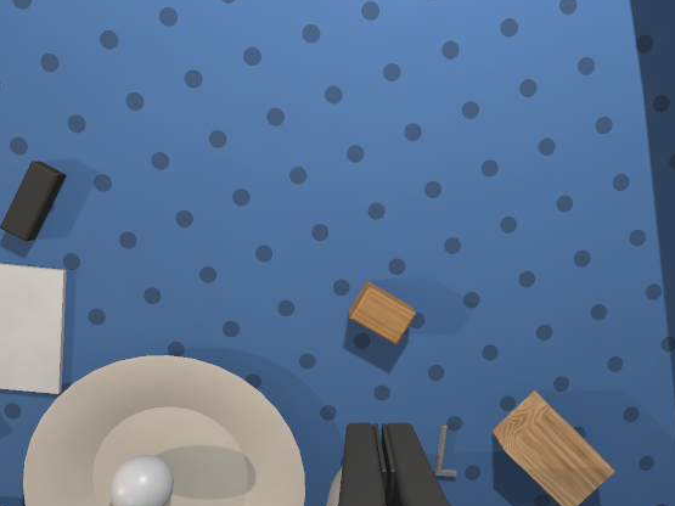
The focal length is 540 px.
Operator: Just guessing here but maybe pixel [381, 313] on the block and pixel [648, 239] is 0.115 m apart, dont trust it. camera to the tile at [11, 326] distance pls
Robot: Maybe 0.368 m.
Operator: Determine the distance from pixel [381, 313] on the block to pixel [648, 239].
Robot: Around 0.194 m, point to point.
